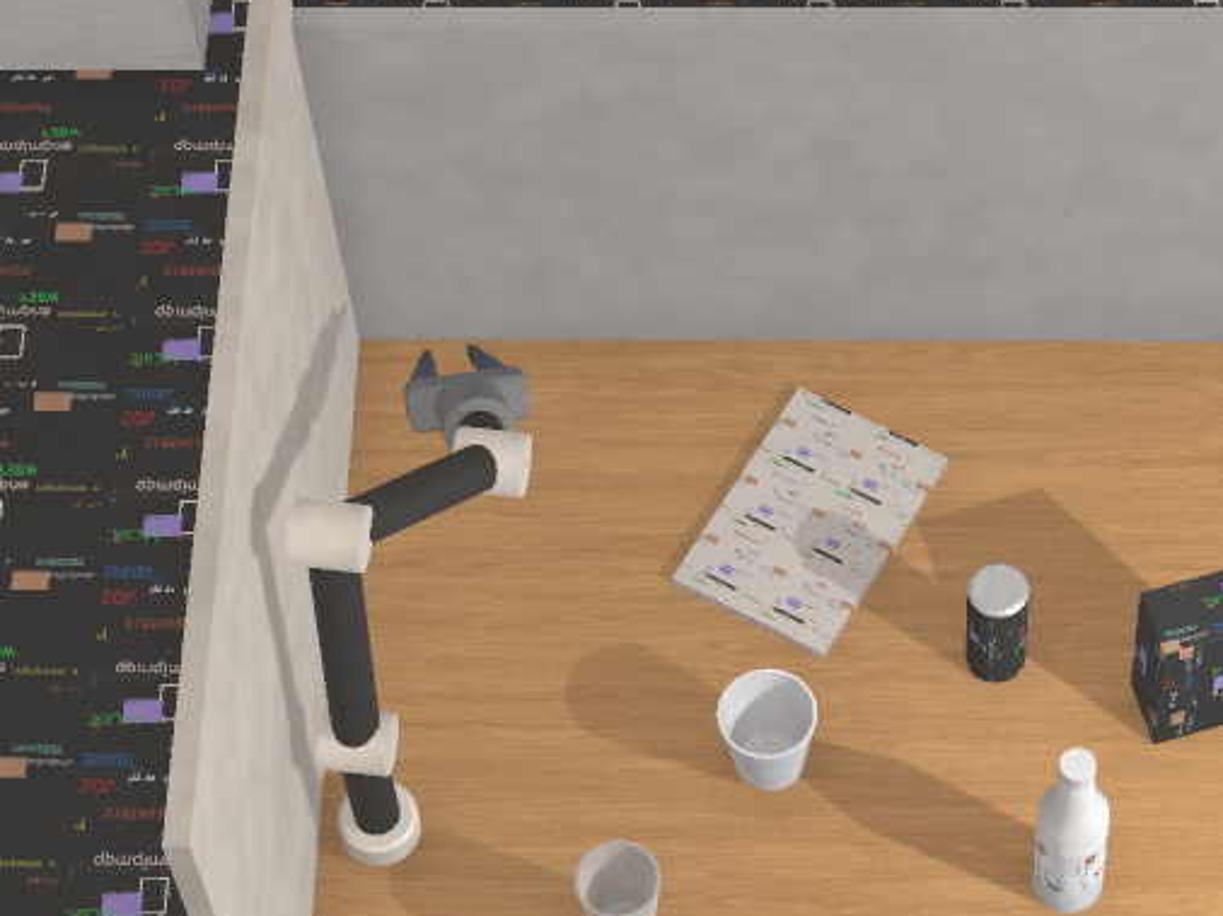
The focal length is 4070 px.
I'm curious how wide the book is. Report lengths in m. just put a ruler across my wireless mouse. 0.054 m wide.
0.16 m
